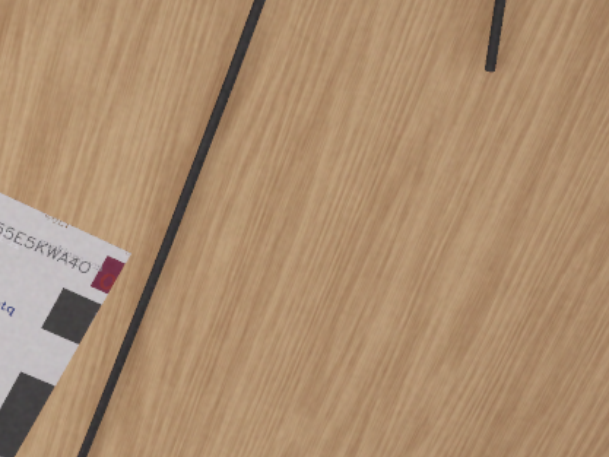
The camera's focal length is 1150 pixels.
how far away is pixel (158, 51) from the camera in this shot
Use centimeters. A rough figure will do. 48 cm
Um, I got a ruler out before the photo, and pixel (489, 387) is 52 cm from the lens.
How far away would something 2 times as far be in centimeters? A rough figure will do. 104 cm
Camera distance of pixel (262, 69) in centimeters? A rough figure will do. 44 cm
